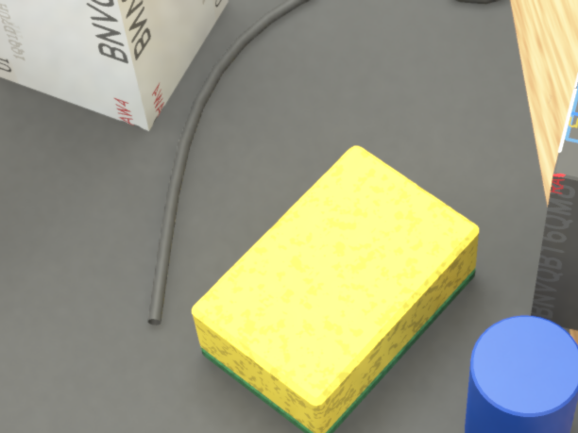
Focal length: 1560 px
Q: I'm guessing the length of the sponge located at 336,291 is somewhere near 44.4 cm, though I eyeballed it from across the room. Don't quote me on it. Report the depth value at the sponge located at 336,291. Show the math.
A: Real size ~ 9.8 cm
Edge pixels: (246, 388), (425, 190)
Size in the image = sqrt((425 - 246)**2 + (388 - 190)**2) = 267 px
Depth = focal length * real size / size in the image = 1560 * 9.8 / 267 = 57.3 cm
